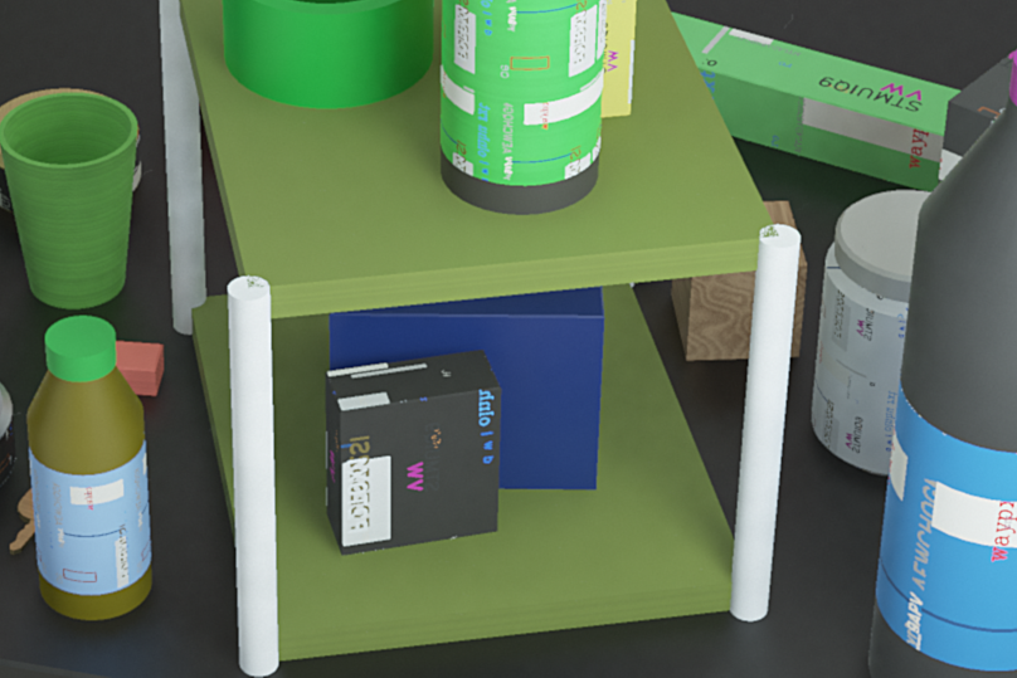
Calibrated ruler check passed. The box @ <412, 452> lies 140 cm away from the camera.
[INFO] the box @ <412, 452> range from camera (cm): 140
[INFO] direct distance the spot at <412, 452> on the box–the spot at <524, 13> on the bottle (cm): 23
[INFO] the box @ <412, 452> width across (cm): 8
